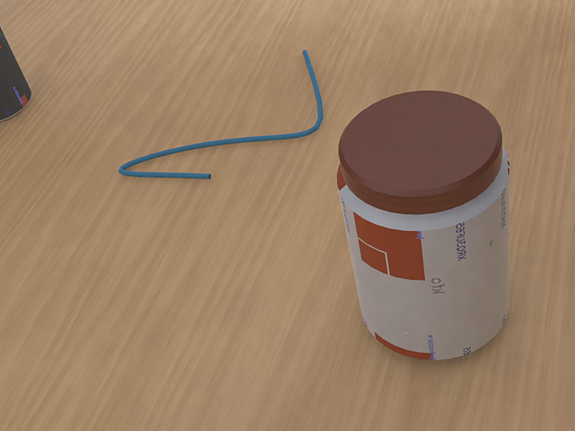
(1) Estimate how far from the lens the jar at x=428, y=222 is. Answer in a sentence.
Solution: I'd estimate 14.7 inches.
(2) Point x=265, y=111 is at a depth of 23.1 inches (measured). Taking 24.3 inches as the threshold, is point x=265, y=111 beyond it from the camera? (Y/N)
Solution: N
